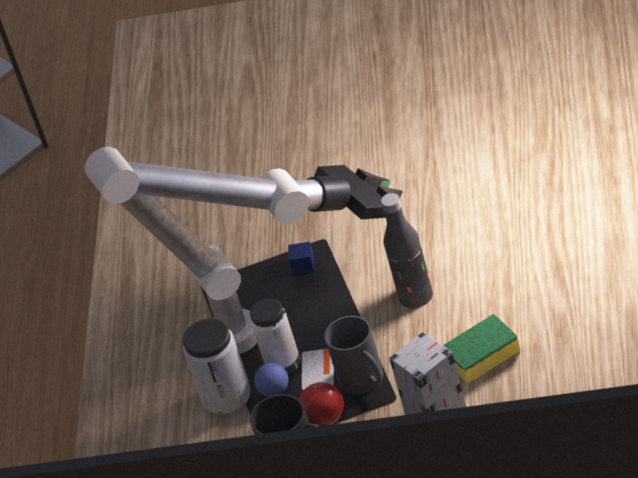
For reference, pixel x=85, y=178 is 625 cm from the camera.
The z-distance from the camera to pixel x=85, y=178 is 625 cm.
